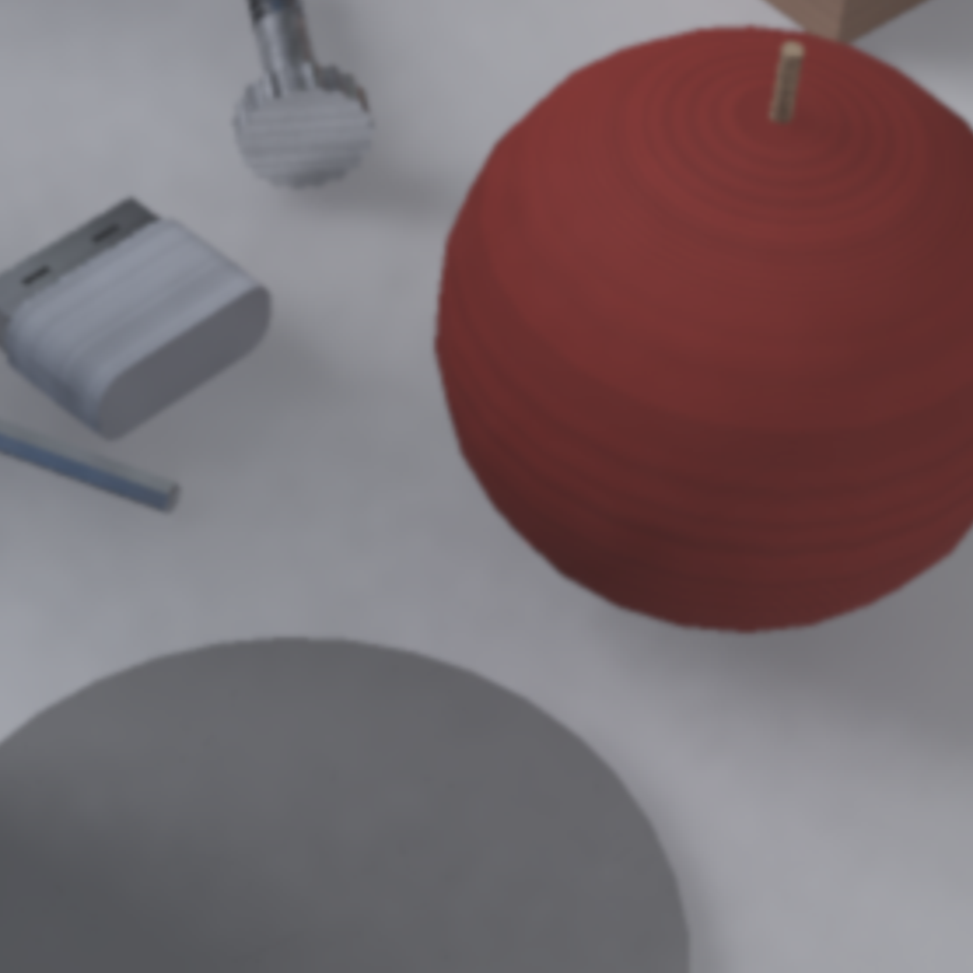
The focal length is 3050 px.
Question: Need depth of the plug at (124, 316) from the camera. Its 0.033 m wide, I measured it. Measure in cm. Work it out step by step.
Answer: Actual size = 3.3 cm, as given
Endpoints: (25, 378), (215, 253)
Size in the image = √((215 - 25)² + (378 - 253)²) = 227 px
Depth = focal length · actual size / size in the image = 3050 · 3.3 / 227 = 44.3 cm
